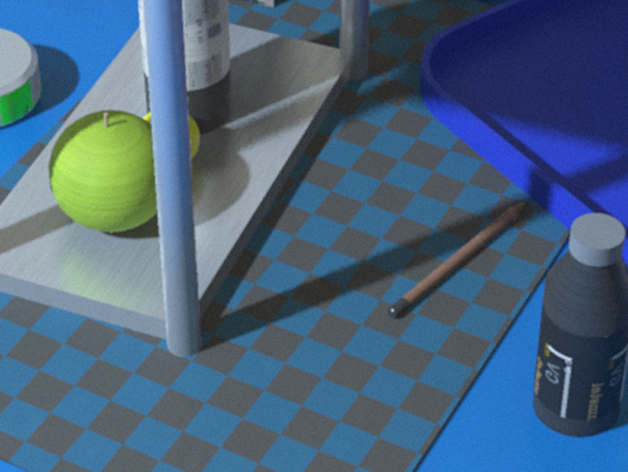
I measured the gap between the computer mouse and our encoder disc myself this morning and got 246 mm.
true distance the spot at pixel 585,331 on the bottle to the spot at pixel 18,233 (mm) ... 387
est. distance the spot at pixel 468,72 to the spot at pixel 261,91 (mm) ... 156
